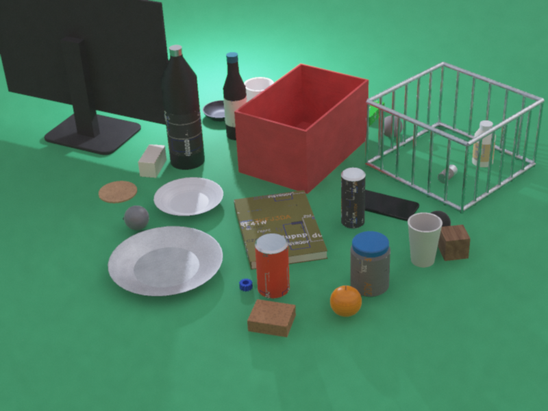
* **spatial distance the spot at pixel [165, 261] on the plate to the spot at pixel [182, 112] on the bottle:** 1.4 feet
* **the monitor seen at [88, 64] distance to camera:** 7.8 feet
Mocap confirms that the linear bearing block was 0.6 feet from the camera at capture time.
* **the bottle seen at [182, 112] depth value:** 7.3 feet
